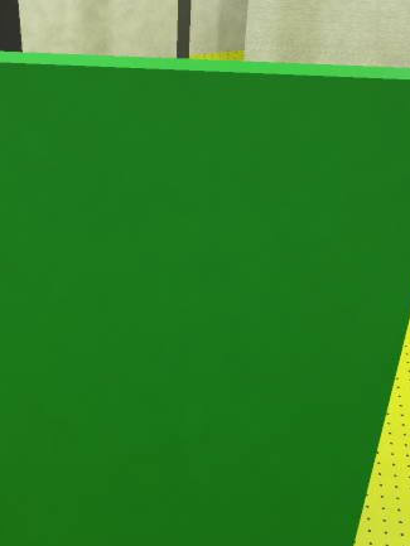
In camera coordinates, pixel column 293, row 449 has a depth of 0.85 m.
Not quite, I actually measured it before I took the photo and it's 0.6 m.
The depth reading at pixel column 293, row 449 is 0.6 m.
